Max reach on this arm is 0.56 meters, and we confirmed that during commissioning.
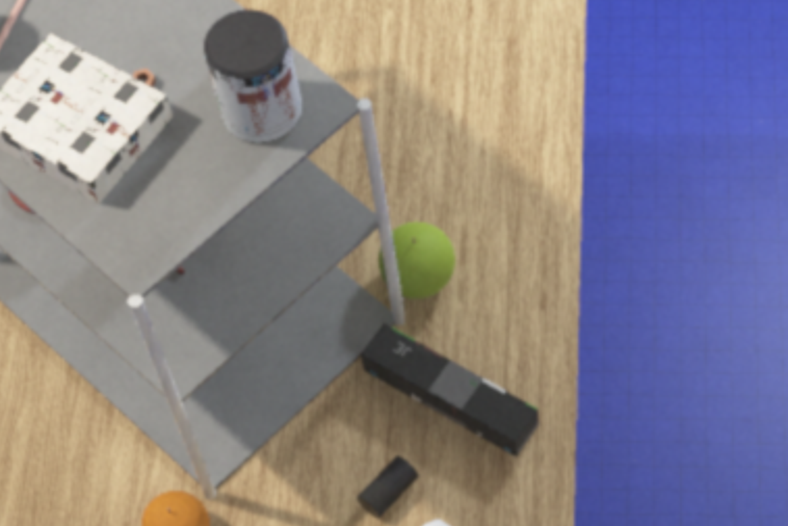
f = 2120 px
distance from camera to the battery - 2.19 meters
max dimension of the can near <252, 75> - 0.12 meters
